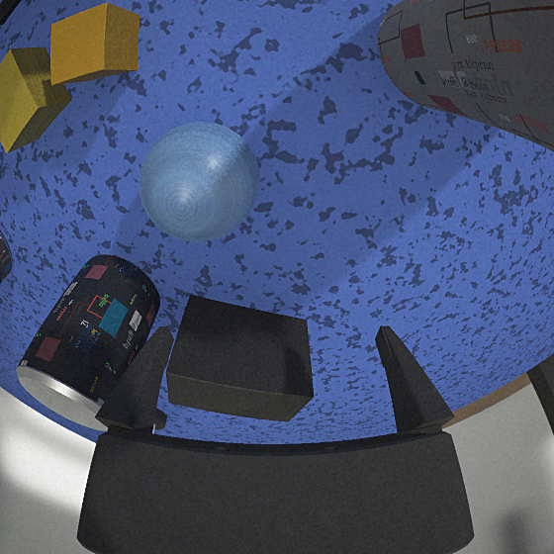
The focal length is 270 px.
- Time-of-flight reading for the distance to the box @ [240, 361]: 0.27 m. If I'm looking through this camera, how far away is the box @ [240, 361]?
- 0.27 m
